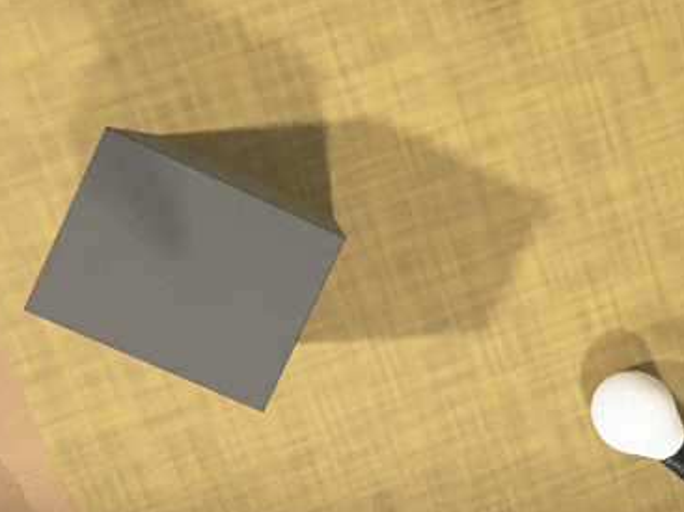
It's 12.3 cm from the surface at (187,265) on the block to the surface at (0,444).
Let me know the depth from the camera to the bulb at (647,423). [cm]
Depth: 24.7 cm.
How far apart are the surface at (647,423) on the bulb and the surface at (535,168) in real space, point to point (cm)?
I get 8.9 cm.
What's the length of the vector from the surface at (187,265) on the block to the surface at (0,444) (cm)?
12.3 cm
